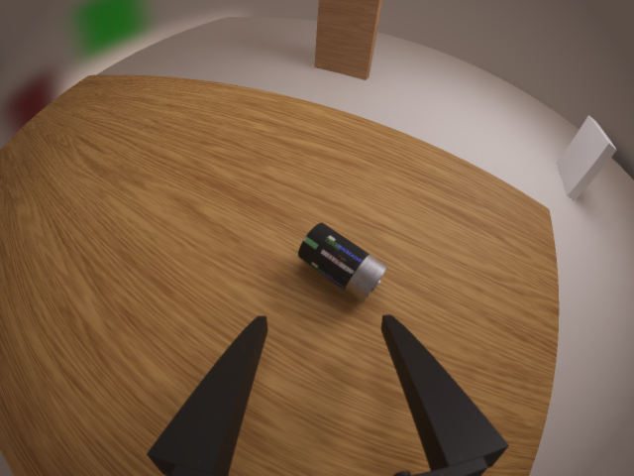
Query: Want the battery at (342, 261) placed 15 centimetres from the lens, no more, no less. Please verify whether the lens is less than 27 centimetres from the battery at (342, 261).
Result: yep
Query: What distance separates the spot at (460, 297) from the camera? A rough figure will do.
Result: about 20 centimetres
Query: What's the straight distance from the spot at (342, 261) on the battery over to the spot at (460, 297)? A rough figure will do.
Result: about 12 centimetres
